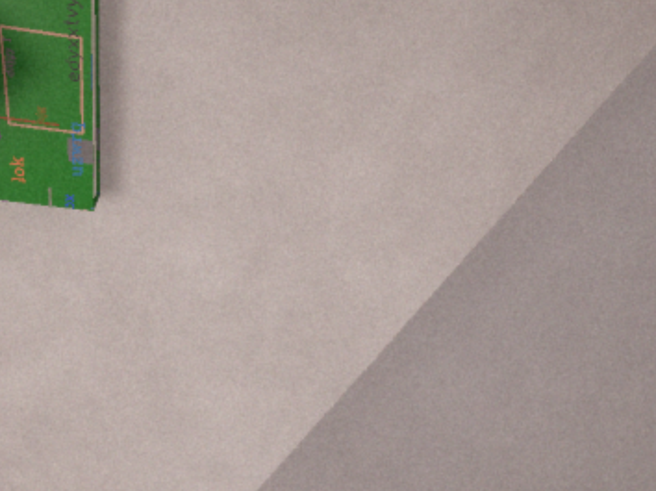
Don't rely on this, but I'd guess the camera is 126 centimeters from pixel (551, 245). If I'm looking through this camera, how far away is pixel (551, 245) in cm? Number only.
147
